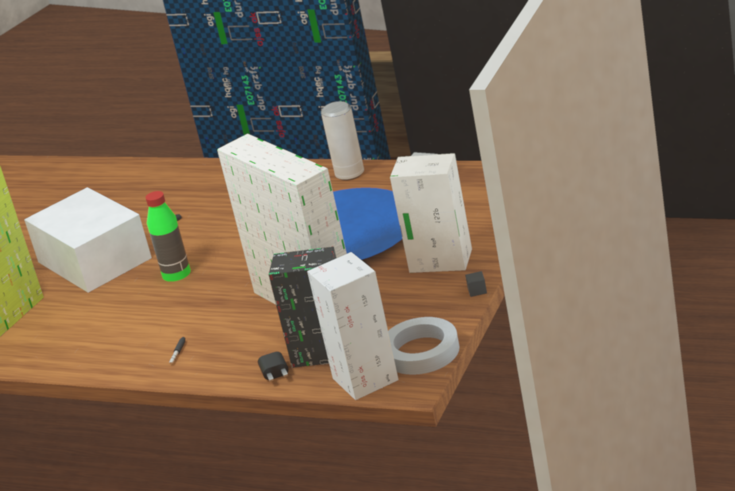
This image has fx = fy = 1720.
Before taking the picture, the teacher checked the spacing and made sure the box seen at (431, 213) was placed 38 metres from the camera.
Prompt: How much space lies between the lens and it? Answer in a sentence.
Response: Roughly 2.67 metres. The 38 metres figure must have the wrong number or unit.

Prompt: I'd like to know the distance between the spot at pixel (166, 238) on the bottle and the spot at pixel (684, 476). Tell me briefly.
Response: Just about 1.07 metres.

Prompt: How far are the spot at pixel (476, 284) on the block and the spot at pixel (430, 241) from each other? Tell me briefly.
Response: Approximately 0.12 metres.

